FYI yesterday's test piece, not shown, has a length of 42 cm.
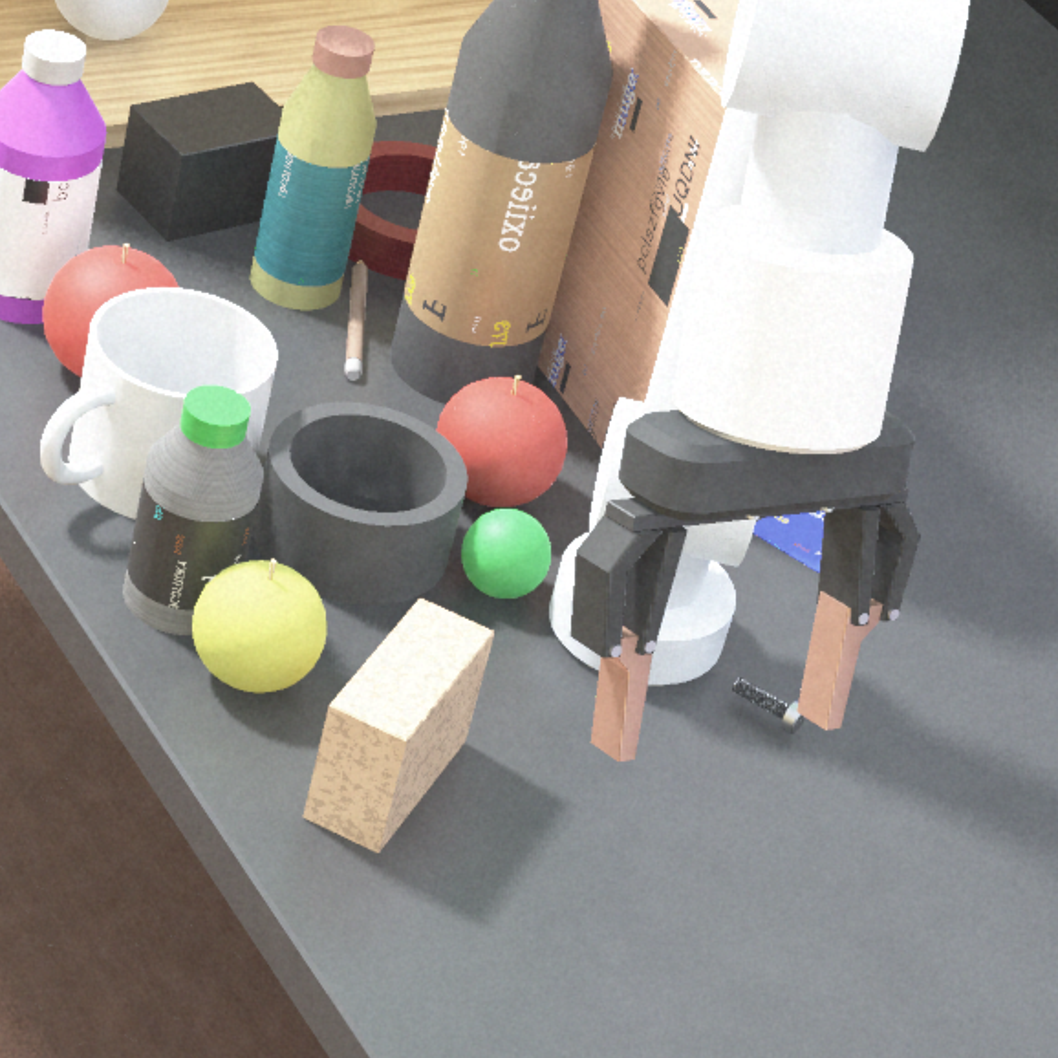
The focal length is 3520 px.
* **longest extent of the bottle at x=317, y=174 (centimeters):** 16
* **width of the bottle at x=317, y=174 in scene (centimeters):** 5
